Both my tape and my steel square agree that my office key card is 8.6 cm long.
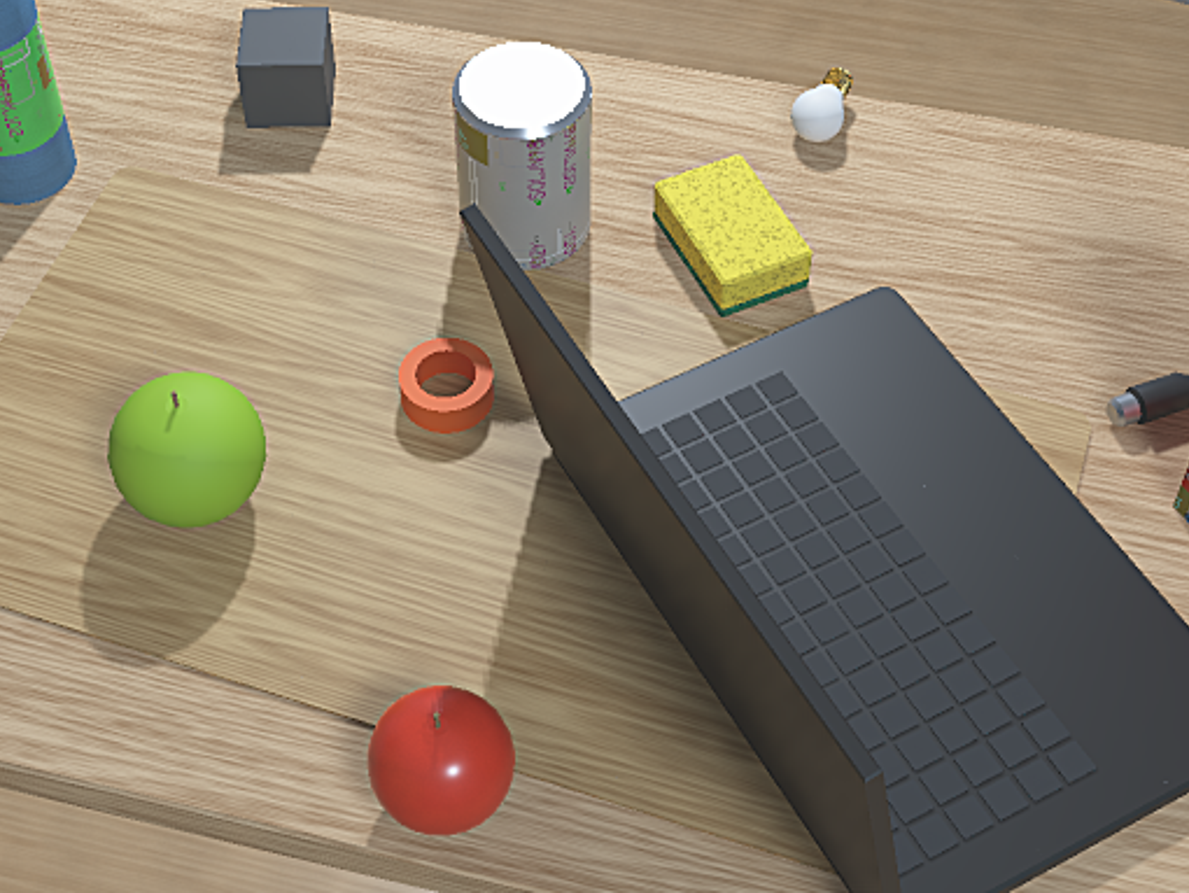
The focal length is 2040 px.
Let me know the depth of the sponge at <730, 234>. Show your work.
True size ~ 8.9 cm
Opposite edges: (690, 171), (774, 297)
Apparent size = sqrt((774 - 690)**2 + (297 - 171)**2) = 151 px
Depth = focal length * true size / apparent size = 2040 * 8.9 / 151 = 120.2 cm
